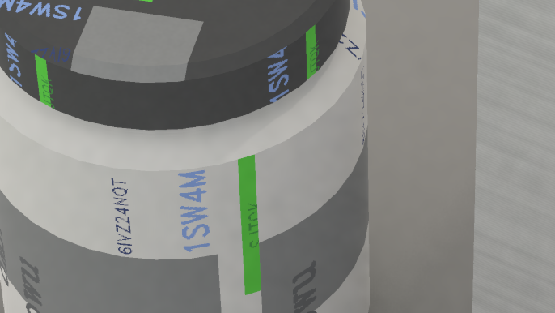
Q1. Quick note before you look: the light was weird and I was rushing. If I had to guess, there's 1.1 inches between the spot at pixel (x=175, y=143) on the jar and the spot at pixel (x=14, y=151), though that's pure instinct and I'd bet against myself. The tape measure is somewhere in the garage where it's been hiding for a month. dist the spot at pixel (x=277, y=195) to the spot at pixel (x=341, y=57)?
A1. Approximately 1.1 inches

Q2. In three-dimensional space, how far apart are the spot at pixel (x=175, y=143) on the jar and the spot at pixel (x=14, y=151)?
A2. Approximately 1.2 inches

